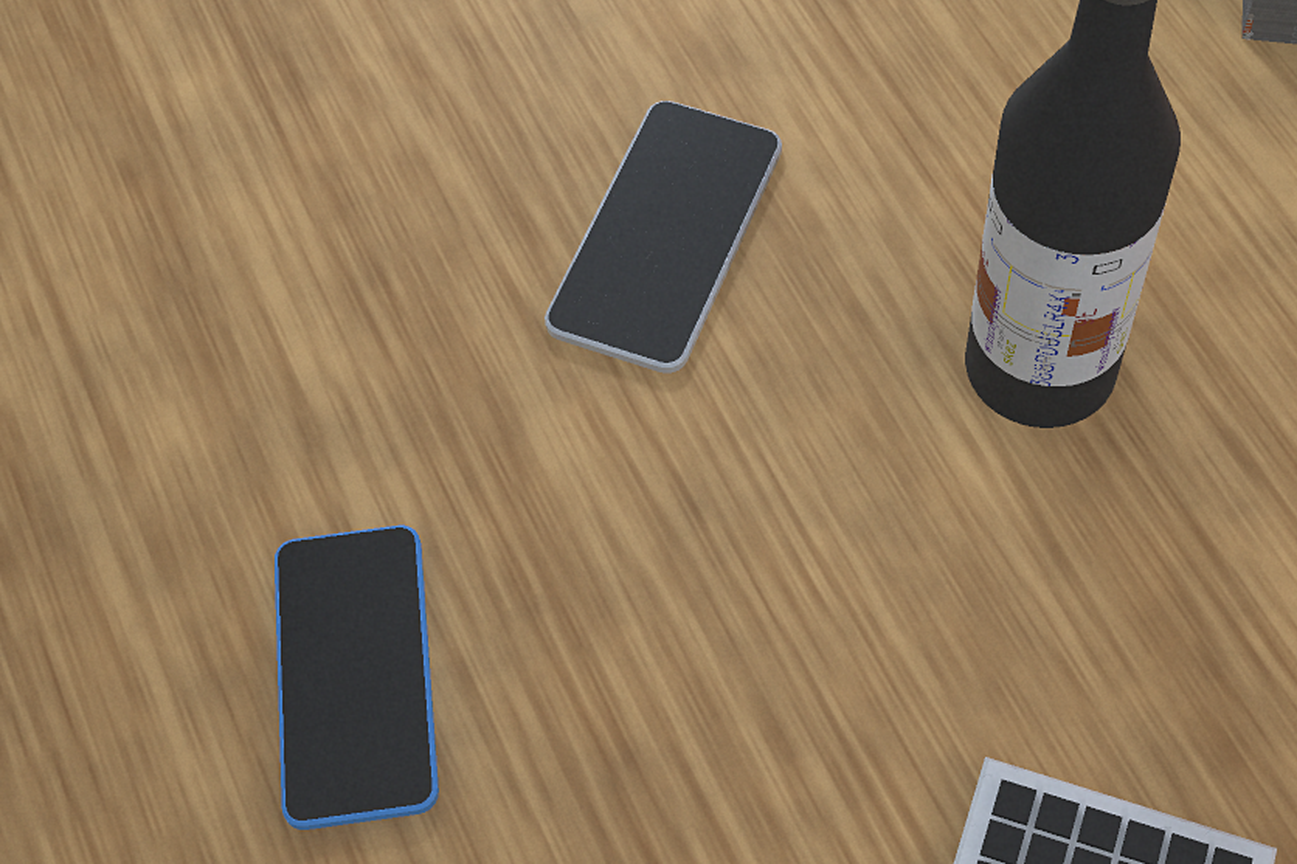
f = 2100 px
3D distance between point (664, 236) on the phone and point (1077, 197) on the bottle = 27.6 centimetres
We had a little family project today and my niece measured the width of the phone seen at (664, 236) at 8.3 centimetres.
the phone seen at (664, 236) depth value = 118.7 centimetres
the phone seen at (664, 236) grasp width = 8.3 centimetres
